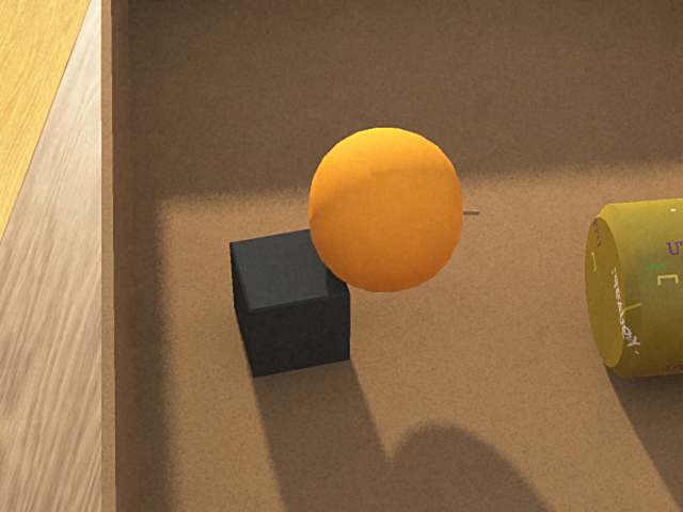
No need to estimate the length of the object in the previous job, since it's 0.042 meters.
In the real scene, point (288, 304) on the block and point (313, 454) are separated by 0.075 meters, point to point.
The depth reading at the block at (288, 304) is 0.734 meters.
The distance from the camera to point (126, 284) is 0.739 meters.
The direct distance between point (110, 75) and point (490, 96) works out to 0.273 meters.
